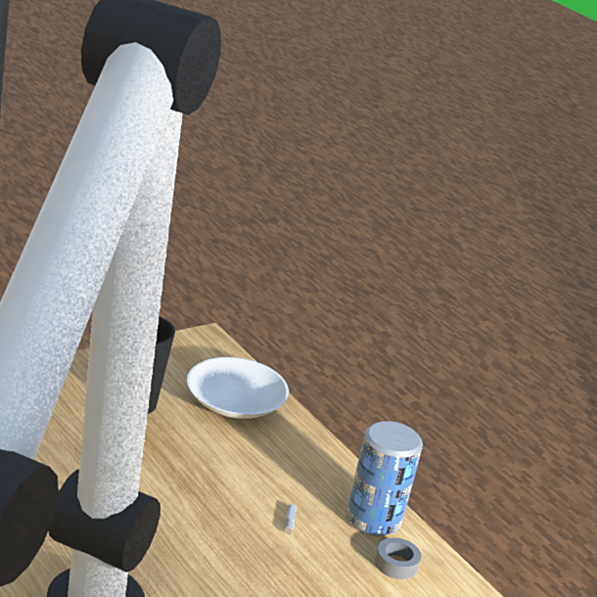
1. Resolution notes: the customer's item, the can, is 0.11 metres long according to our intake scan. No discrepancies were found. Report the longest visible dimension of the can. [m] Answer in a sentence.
The overall length of the can works out to 0.11 metres.
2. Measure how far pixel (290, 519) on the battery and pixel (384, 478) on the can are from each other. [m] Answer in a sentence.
Between pixel (290, 519) on the battery and pixel (384, 478) on the can, the distance is 0.1 metres.
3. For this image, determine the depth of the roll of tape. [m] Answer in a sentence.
In camera coordinates, the roll of tape has a depth of 1.21 metres.
